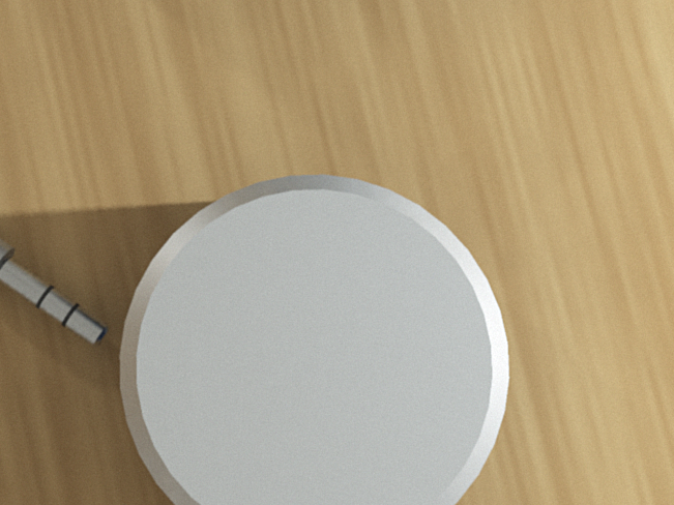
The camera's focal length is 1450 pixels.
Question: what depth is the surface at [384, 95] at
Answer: 35.5 centimeters

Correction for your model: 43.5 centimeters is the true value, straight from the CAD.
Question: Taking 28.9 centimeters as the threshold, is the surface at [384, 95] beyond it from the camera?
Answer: yes

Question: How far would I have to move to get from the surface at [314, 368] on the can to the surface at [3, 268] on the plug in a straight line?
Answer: 9.9 centimeters

